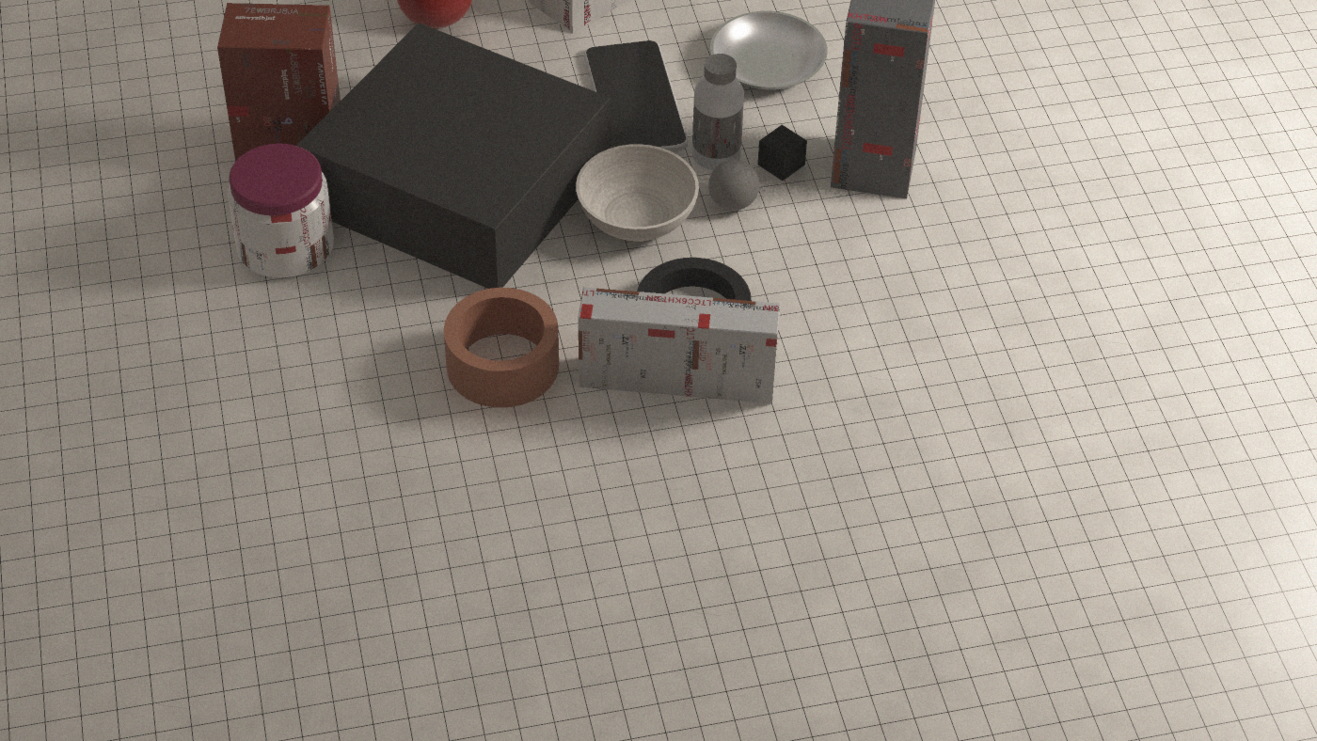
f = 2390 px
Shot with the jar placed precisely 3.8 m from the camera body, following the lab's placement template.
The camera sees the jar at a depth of 3.8 m.
